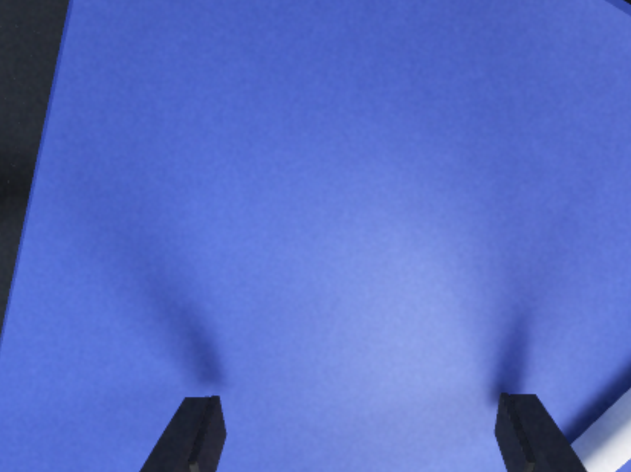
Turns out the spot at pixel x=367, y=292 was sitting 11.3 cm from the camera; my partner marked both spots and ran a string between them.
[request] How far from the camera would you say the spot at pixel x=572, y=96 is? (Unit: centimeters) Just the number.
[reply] 8.1
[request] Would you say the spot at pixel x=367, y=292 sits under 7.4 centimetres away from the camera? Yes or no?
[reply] No.
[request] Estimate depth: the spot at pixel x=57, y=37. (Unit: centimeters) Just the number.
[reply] 92.3
